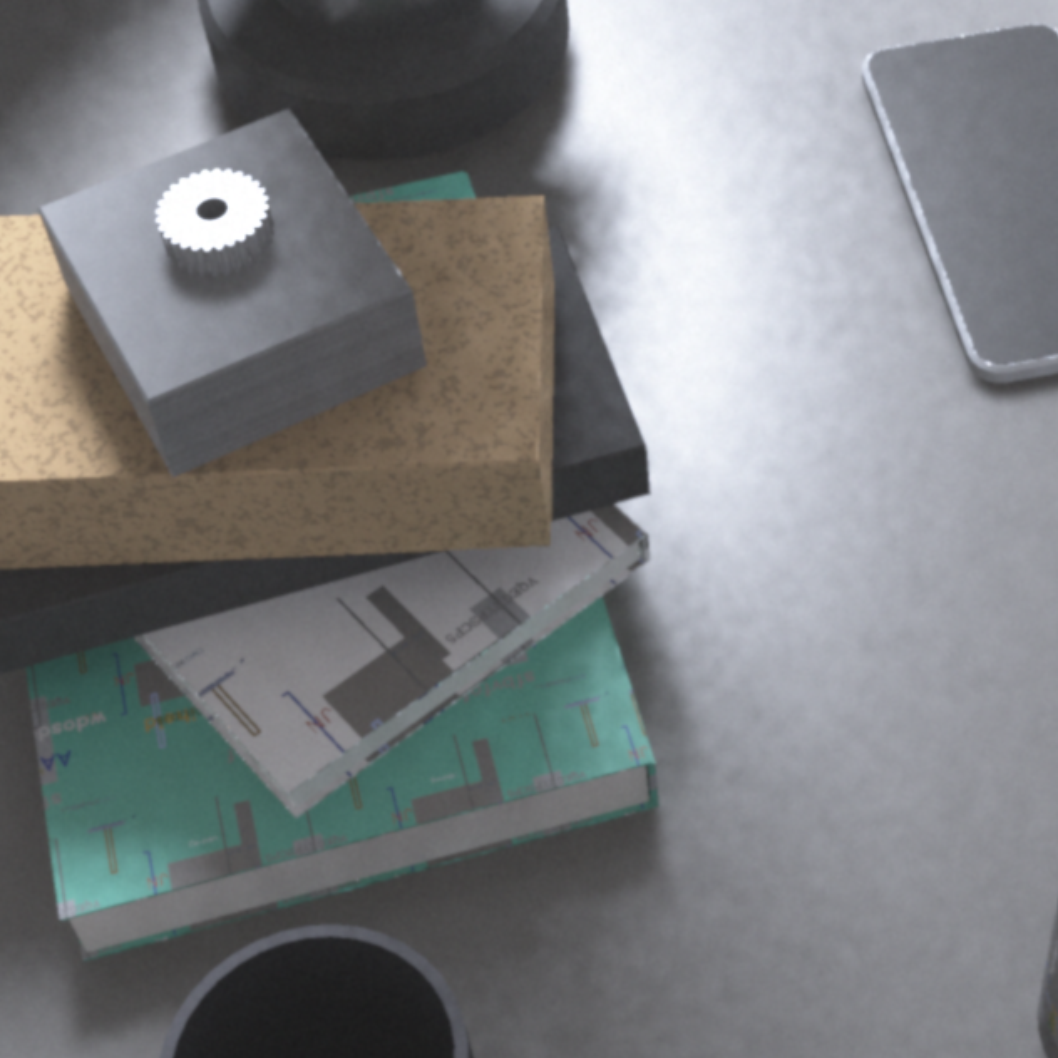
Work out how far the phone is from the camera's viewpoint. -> 79.4 cm
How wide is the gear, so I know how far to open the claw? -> 2.8 cm
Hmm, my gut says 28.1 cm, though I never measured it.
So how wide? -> 2.8 cm
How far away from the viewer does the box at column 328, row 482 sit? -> 61.5 cm
